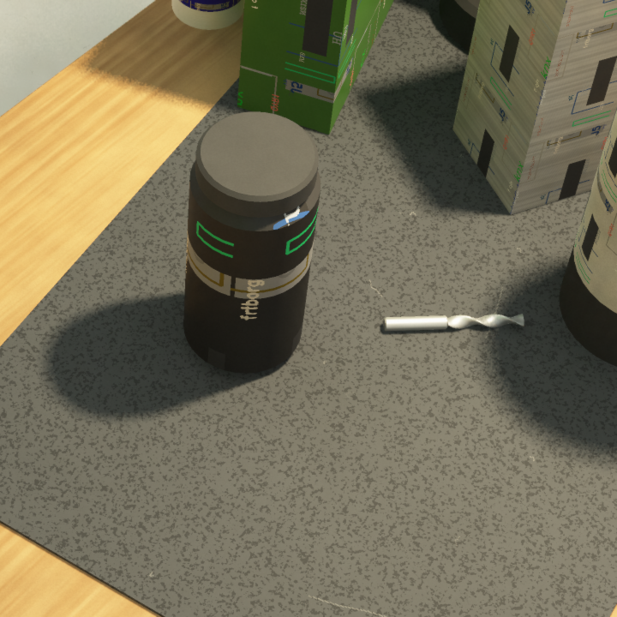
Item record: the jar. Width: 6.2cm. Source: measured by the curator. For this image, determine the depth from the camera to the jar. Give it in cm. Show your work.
True size = 6.2 cm (as stated)
Edge pixels: (187, 239), (312, 245)
Size in the image = √((312 − 187)² + (245 − 239)²) = 125 px
Focal length ≈ 1750 px
Distance = focal length × true size / size in the image = 1750 × 6.2 / 125 = 86.8 cm
